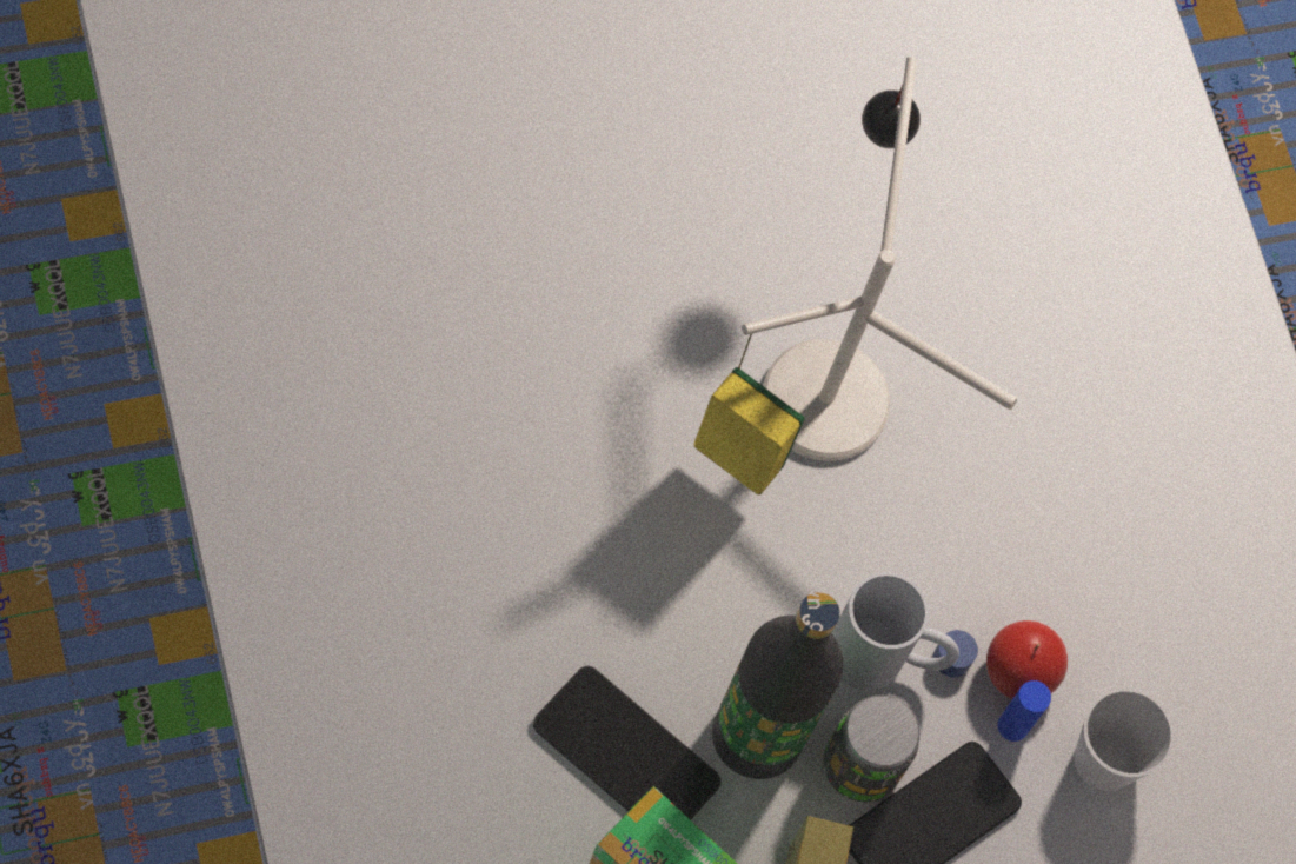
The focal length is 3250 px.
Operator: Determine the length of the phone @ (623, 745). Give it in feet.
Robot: It's about 0.5 feet long.
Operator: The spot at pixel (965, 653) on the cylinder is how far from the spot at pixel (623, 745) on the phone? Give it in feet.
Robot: Estimated: 1 foot.
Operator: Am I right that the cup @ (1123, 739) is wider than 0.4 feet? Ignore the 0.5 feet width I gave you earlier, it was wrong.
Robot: no
